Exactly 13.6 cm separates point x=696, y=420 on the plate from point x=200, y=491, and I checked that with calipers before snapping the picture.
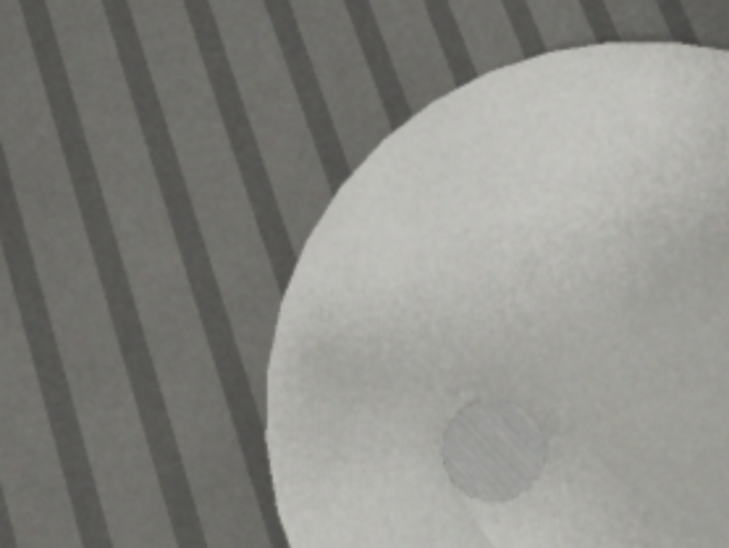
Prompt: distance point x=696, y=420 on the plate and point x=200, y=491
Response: I get 13.6 cm.

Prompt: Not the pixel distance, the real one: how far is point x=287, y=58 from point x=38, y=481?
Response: It comes to 14.2 cm.

